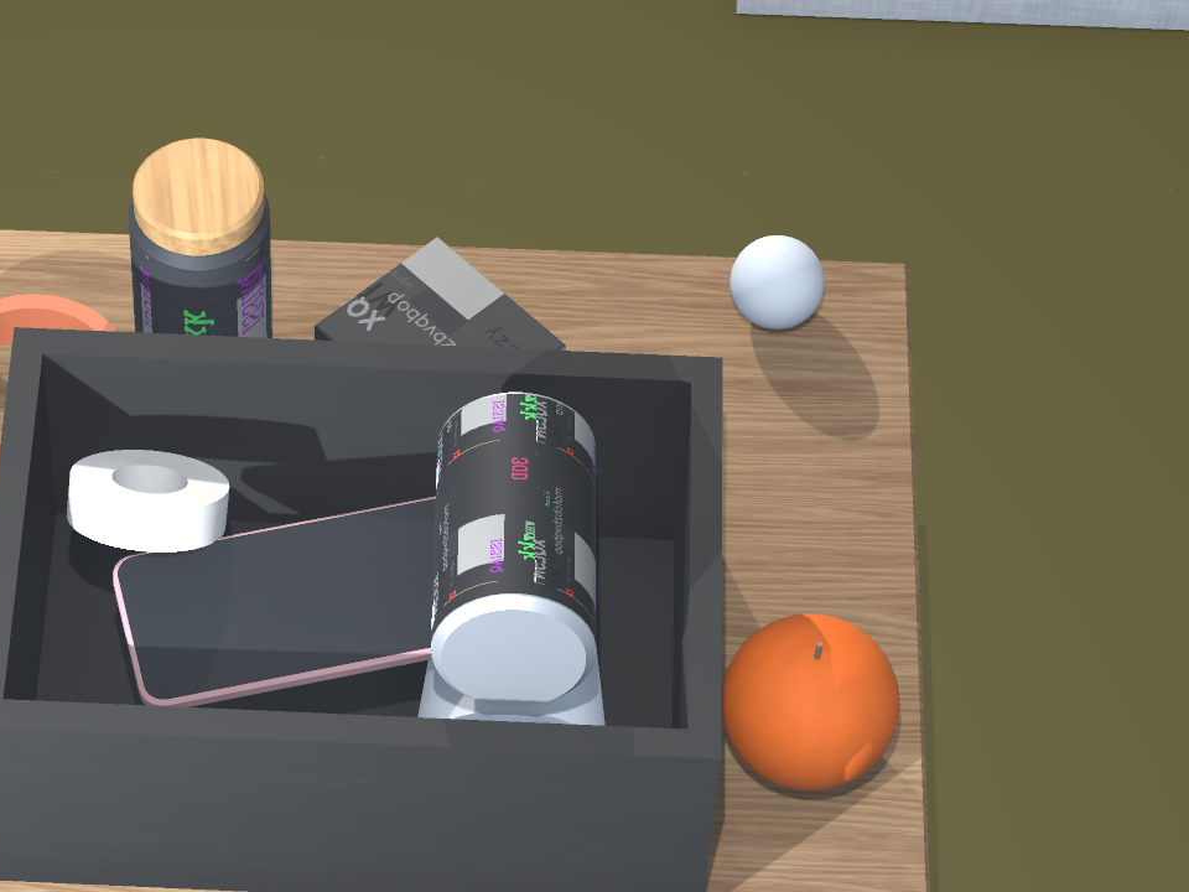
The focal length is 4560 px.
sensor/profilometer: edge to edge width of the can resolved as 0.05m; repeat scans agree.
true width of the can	0.05m
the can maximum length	0.1m
